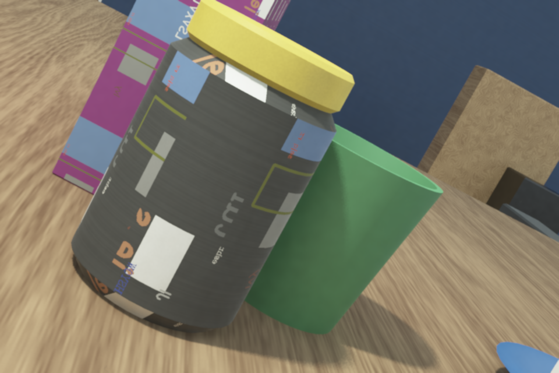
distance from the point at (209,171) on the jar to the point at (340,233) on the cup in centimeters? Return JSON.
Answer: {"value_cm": 9}
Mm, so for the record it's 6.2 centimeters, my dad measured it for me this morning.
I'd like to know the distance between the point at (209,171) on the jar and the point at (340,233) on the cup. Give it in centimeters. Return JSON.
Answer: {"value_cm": 6.2}
